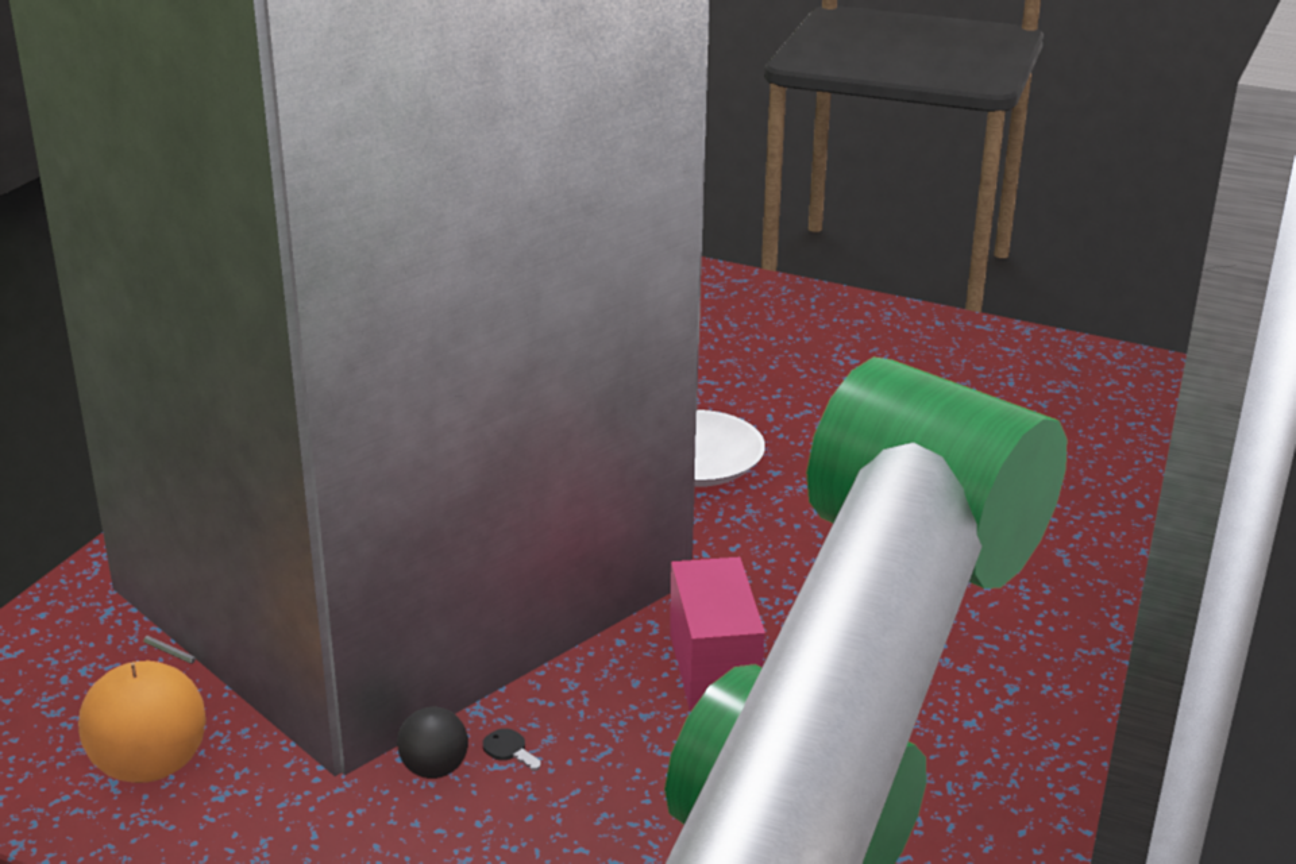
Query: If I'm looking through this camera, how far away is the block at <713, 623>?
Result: 113.2 cm
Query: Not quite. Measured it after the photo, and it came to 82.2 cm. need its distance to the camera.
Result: 82.2 cm
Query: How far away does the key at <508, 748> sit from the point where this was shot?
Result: 80.5 cm
